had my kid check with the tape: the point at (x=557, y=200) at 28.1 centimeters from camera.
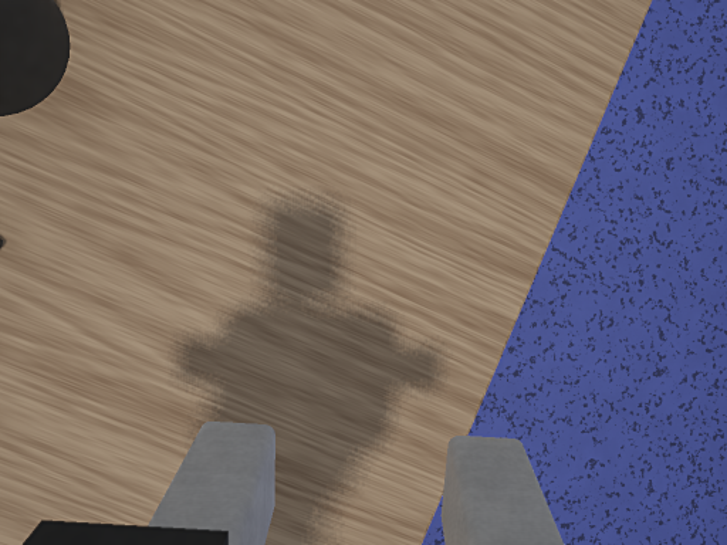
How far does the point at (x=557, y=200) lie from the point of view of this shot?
28.1 centimeters.
